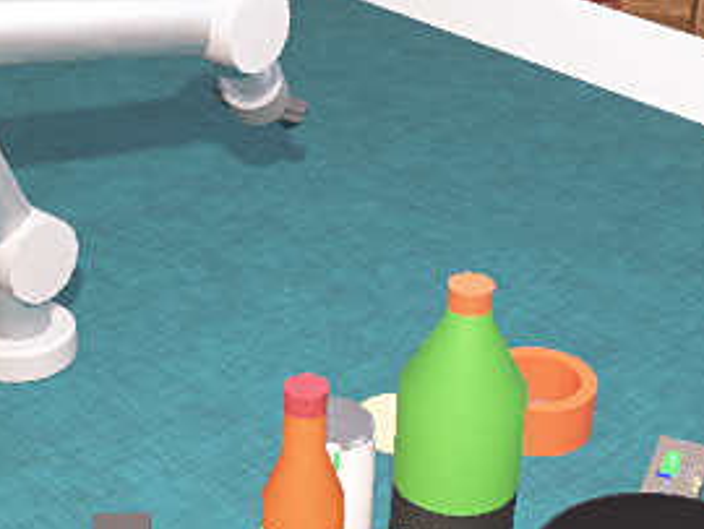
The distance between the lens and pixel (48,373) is 148.1 centimetres.
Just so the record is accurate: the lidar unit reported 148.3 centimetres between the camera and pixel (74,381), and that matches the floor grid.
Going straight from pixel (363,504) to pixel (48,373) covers 37.5 centimetres.
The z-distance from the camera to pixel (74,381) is 148.3 centimetres.
